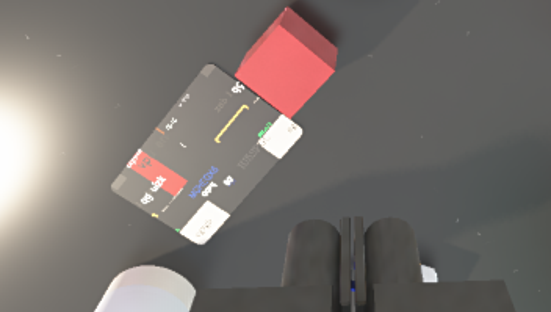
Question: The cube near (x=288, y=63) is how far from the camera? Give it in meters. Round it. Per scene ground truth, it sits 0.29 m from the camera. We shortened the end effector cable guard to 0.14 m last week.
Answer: 0.29 m

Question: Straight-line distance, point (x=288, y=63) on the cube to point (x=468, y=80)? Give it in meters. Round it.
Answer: approx. 0.1 m

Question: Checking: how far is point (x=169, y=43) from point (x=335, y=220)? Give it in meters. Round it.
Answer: approx. 0.14 m

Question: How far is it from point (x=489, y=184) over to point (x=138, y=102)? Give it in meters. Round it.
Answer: approx. 0.2 m

